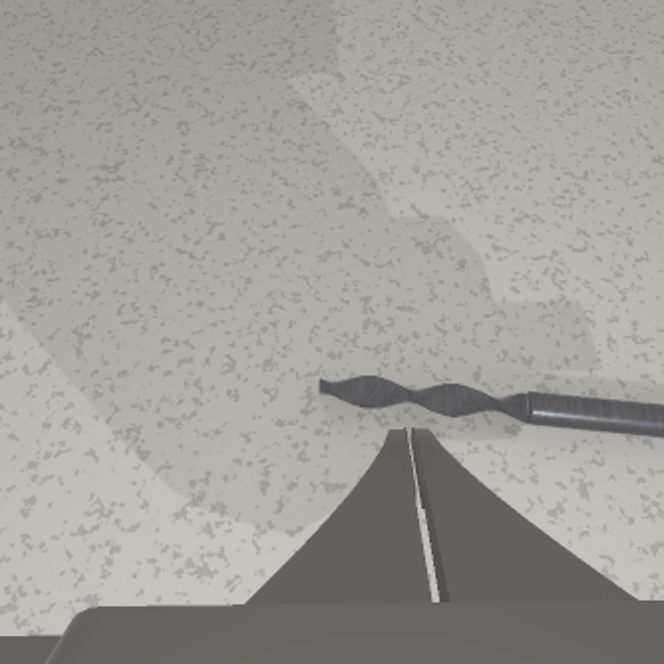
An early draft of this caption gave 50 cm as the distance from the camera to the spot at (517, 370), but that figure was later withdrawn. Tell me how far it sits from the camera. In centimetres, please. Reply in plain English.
That's 15.2 cm.

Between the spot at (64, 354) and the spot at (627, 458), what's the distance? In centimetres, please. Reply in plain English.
I'd say 15.3 cm.

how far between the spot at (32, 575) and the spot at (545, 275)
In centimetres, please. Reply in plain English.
approx 15.6 cm

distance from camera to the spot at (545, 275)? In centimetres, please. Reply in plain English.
I'd estimate 16.8 cm.

